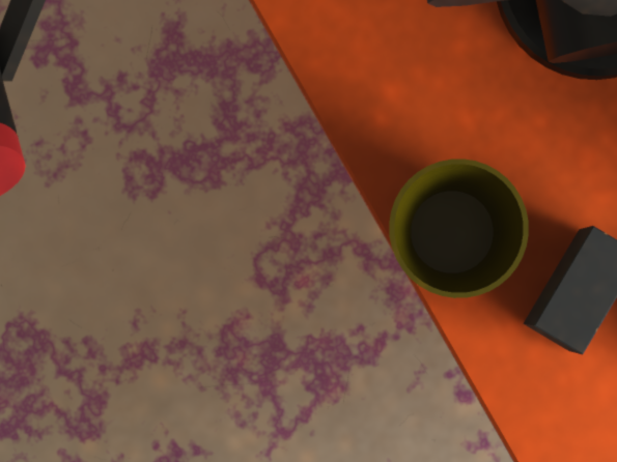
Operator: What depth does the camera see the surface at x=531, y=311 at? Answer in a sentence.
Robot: The depth is 1.51 meters.
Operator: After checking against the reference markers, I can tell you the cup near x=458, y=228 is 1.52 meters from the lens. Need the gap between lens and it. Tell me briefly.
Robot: 1.52 meters.
